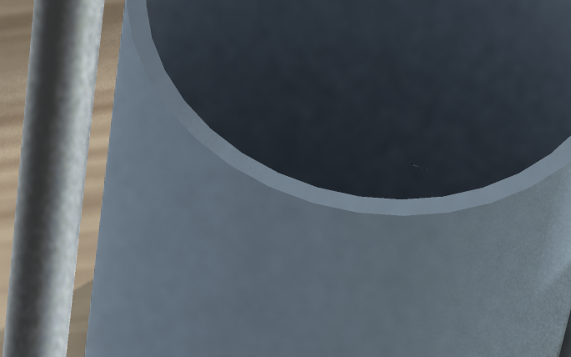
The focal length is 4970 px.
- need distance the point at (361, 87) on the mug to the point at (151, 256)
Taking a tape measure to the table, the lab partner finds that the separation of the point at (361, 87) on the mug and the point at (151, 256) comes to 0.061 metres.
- The answer is 0.061 metres.
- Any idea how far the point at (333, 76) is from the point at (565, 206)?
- 0.07 metres
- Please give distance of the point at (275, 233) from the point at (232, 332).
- I get 0.025 metres.
